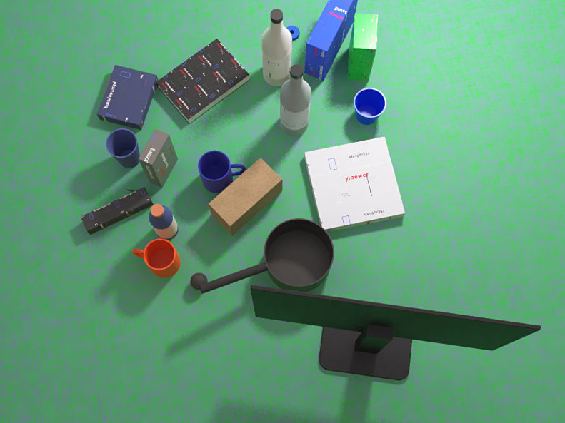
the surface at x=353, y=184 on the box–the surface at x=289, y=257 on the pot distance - 0.25 m.
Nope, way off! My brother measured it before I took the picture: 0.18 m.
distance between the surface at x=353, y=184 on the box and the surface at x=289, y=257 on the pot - 0.18 m.
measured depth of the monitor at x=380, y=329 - 1.15 m.
